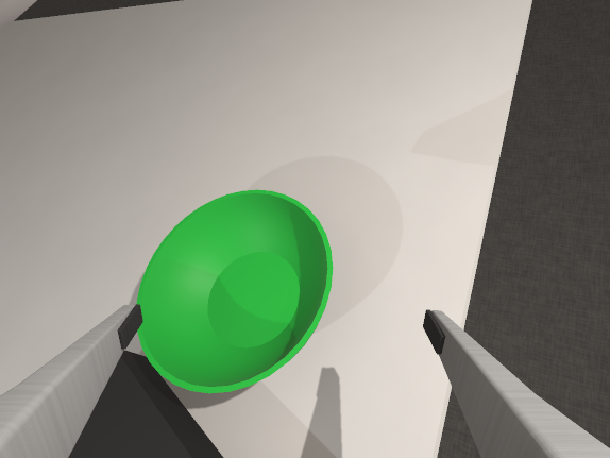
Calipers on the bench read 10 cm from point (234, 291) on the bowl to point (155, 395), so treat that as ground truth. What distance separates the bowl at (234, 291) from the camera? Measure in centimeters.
31.5
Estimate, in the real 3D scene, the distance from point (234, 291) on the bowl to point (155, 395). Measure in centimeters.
10
